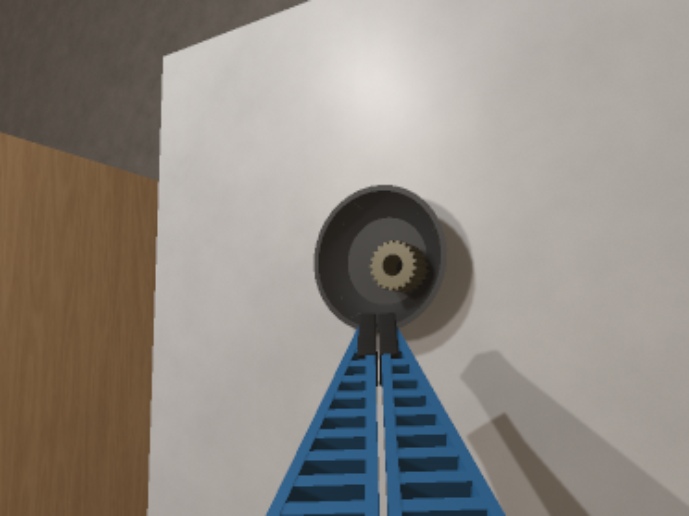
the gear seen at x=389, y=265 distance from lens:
24.1 centimetres
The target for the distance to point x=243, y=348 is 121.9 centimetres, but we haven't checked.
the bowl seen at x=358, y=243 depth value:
26.5 centimetres
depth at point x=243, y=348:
30.5 centimetres
